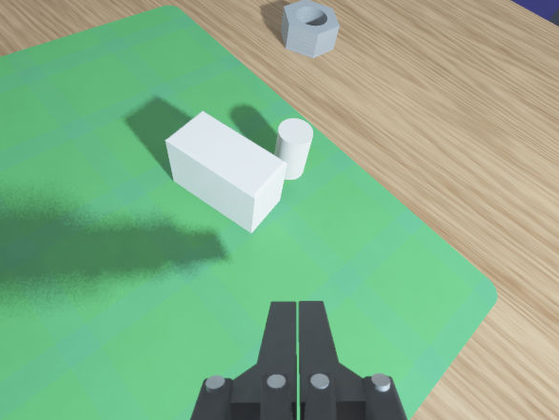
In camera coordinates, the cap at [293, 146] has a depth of 19.4 centimetres.
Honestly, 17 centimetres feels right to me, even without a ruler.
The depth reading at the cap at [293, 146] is 19.4 centimetres.
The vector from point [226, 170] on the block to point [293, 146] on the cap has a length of 4.1 centimetres.
